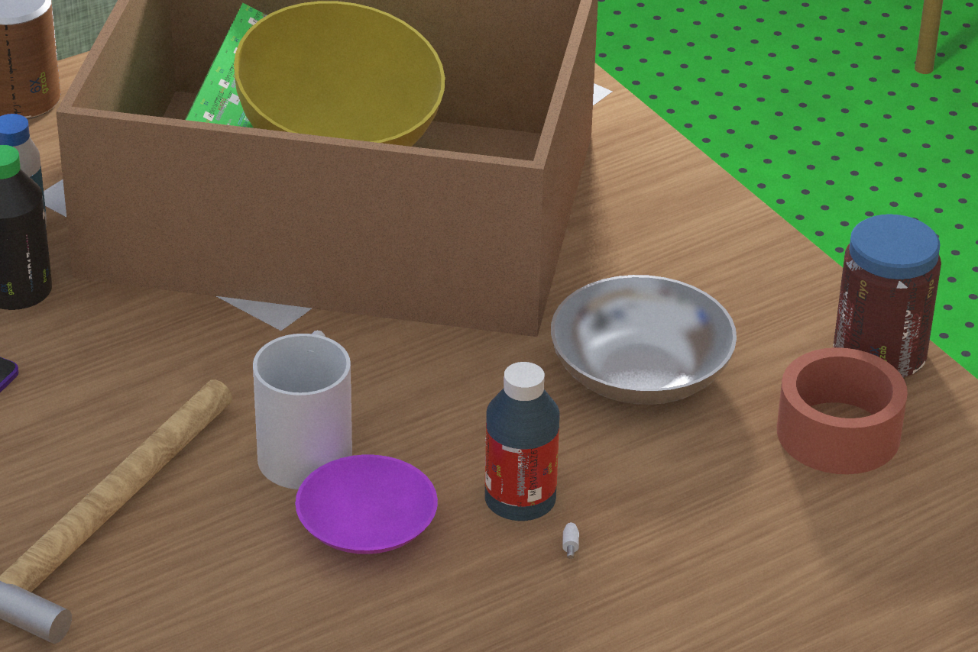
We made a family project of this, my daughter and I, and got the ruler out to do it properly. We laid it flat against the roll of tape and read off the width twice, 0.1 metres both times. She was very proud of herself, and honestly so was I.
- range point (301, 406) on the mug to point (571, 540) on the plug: 0.2 metres.
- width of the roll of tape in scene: 0.1 metres.
